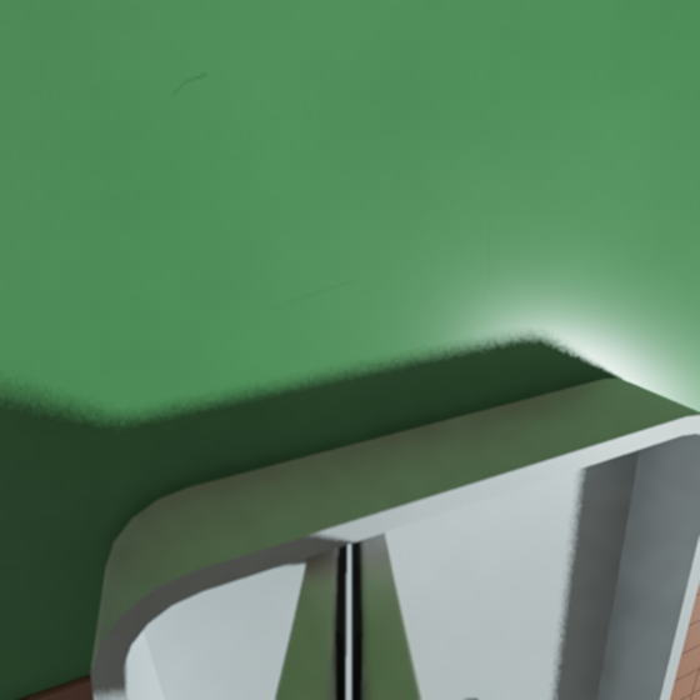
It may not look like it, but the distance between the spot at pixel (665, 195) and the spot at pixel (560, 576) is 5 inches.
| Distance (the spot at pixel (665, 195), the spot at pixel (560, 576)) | 5 inches |
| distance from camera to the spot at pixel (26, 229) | 3 inches |
